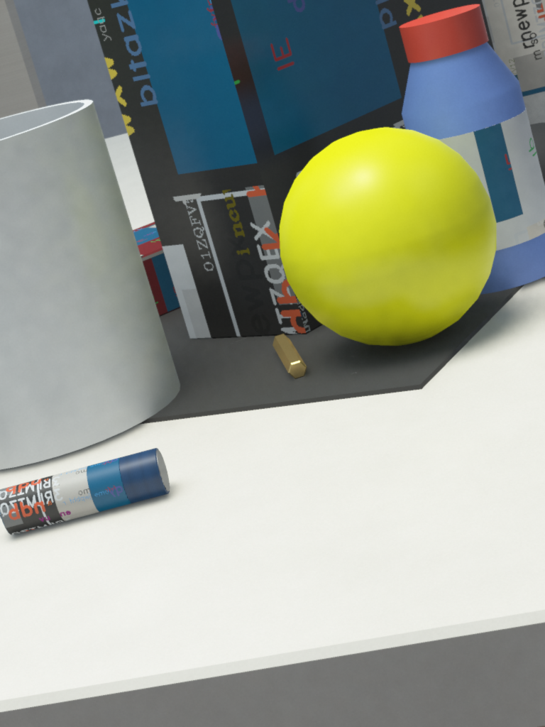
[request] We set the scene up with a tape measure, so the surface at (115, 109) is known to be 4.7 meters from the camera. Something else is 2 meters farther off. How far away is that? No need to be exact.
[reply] 6.7 meters.
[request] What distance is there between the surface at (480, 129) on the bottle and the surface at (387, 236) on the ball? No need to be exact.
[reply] ~0.08 meters.
